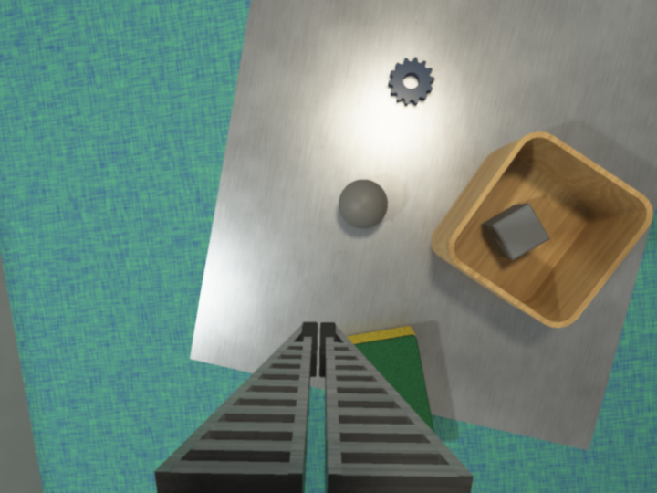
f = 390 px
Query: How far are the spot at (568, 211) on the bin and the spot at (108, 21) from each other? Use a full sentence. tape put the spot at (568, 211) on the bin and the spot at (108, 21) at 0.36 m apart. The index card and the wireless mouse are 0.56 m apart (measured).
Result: From the spot at (568, 211) on the bin to the spot at (108, 21) it is 0.36 m.
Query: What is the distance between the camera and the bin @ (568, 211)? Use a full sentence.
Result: Measured from the camera, the bin @ (568, 211) is 0.269 m away.
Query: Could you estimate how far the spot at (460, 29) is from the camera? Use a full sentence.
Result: The range from the camera to the spot at (460, 29) is 0.267 m.
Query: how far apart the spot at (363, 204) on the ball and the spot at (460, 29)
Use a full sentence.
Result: The spot at (363, 204) on the ball and the spot at (460, 29) are 0.142 m apart.
